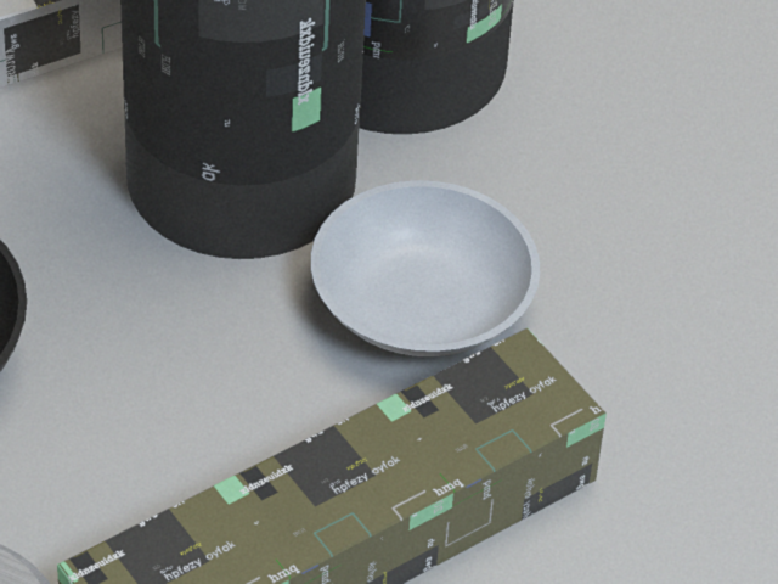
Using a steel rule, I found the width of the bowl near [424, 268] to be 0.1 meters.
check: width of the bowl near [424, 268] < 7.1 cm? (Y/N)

N

